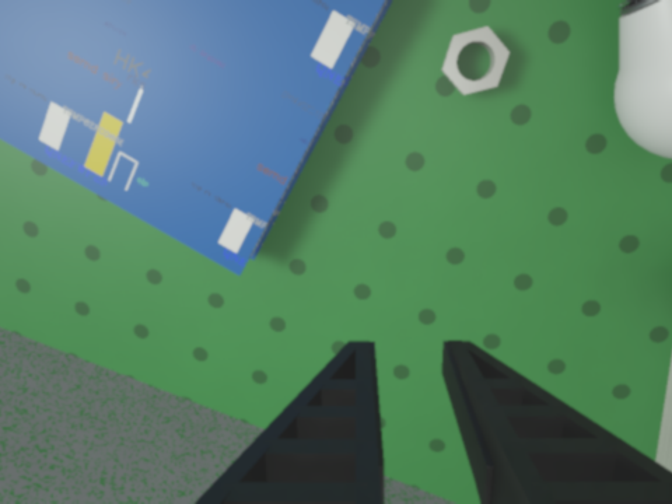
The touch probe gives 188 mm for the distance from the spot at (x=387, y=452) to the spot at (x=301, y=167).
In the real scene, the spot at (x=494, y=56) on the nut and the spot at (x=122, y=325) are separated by 264 mm, point to point.
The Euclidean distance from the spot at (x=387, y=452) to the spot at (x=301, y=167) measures 188 mm.
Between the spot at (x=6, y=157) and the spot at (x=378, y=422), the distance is 292 mm.
